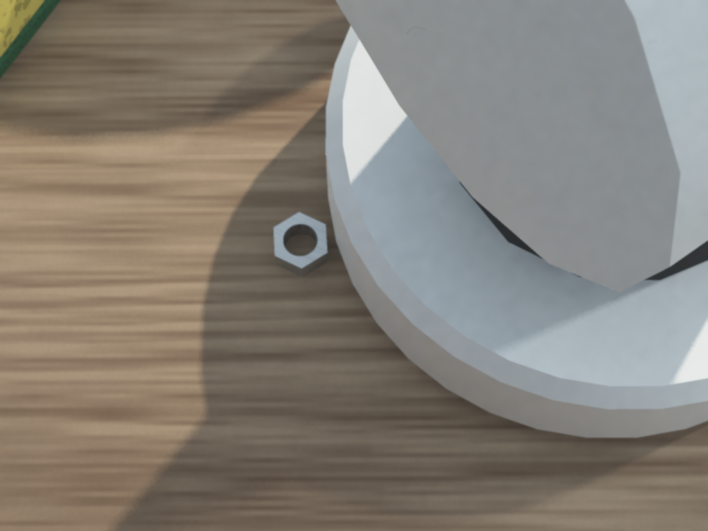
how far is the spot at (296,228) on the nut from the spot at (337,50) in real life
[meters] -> 0.053
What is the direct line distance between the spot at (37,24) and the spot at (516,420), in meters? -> 0.162
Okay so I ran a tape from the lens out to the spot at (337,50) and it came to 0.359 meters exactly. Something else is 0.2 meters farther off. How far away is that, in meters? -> 0.559
